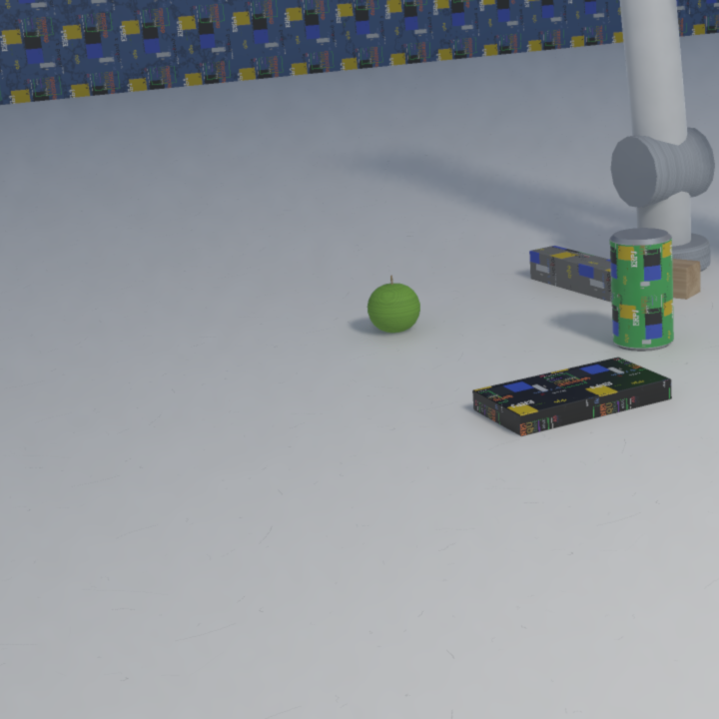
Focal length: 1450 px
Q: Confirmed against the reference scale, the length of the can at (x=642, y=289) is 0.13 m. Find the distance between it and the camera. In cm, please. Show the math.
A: Actual size = 13.0 cm (given)
Edges: (640, 228), (643, 350)
Size in pixels = sqrt((643 - 640)^2 + (350 - 228)^2) = 122 px
Depth = focal length * actual size / size in pixels = 1450 * 13.0 / 122 = 154.5 cm
